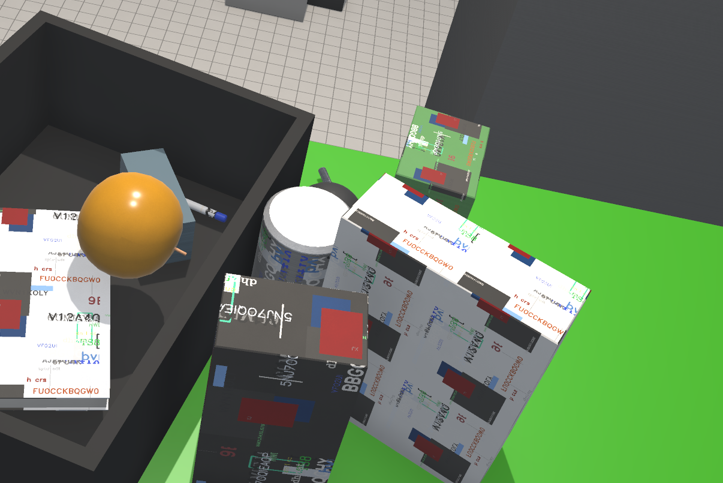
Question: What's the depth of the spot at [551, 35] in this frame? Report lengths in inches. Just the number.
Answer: 61.2

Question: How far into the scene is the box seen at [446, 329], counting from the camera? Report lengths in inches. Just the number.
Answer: 26.3

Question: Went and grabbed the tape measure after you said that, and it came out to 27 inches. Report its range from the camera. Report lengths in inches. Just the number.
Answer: 27

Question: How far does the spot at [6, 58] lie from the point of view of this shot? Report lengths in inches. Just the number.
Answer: 33.1

